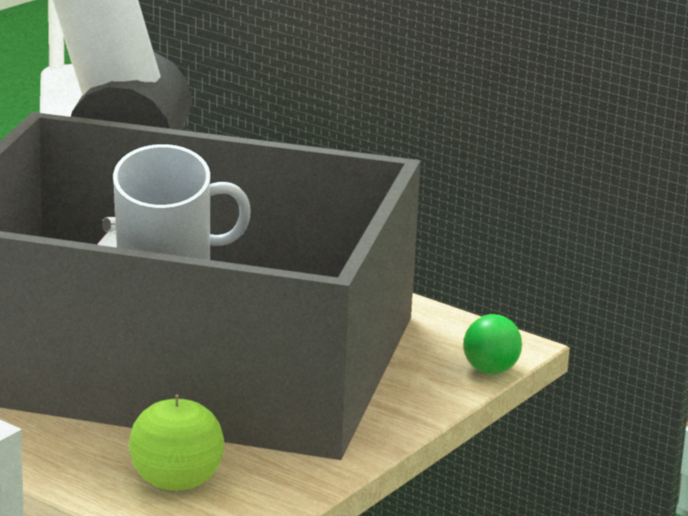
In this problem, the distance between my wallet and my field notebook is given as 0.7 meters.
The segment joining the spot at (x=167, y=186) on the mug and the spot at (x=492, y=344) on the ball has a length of 0.3 meters.
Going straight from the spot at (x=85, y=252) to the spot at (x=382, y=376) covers 0.3 meters.
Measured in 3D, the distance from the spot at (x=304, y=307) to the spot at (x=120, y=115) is 0.4 meters.
